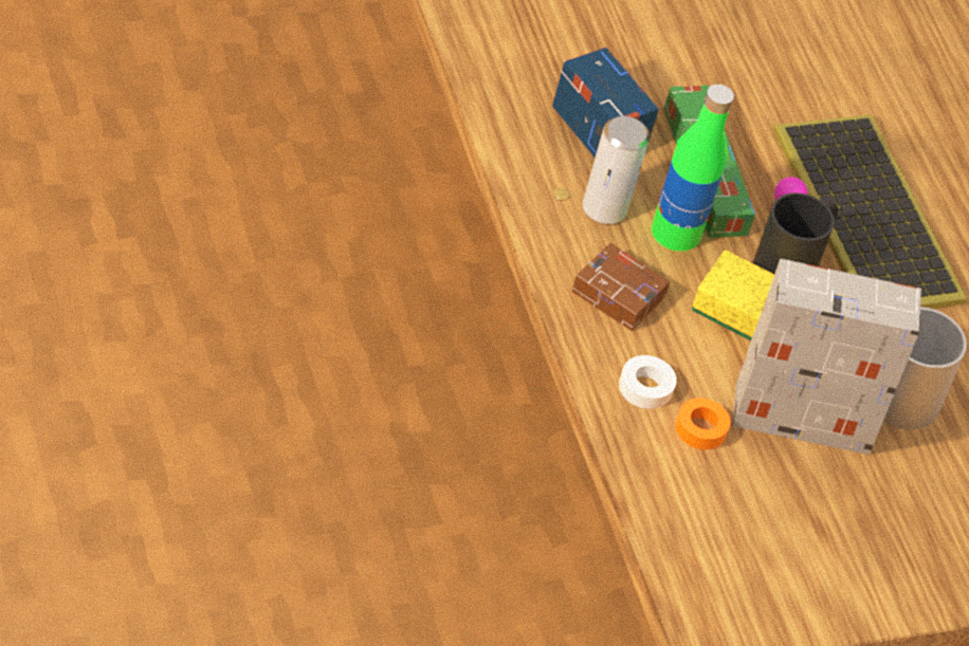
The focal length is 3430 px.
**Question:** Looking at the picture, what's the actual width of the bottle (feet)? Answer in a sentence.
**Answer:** I'd put it at 0.2 ft.

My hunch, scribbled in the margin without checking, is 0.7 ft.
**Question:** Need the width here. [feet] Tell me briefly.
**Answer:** About 0.2 ft.

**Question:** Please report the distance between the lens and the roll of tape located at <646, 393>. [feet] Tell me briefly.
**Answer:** Estimated at 12.4 ft.

